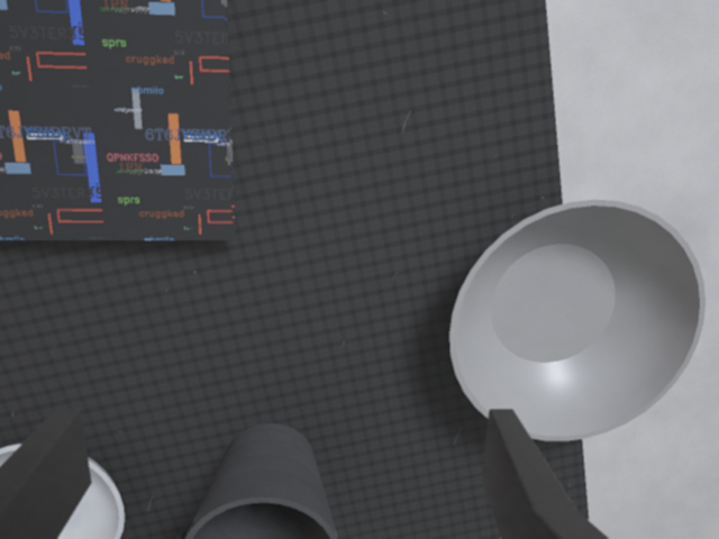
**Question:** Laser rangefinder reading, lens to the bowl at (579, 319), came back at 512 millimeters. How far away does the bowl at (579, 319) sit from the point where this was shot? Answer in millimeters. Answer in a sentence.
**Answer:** The z-distance from the camera to the bowl at (579, 319) is 512 millimeters.

